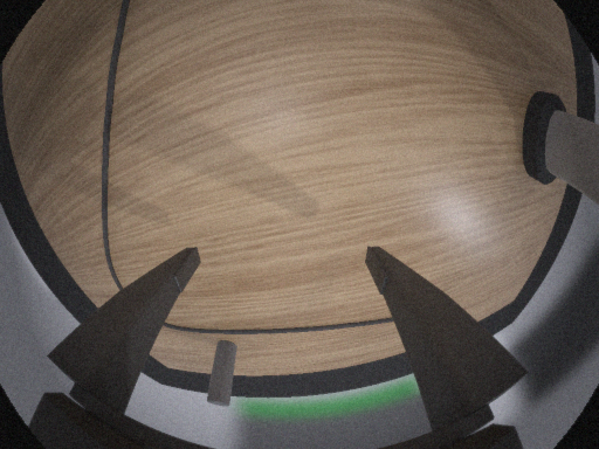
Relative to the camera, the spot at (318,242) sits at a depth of 140 millimeters.
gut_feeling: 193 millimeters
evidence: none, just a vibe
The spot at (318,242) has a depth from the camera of 140 millimeters.
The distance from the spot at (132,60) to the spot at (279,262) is 169 millimeters.
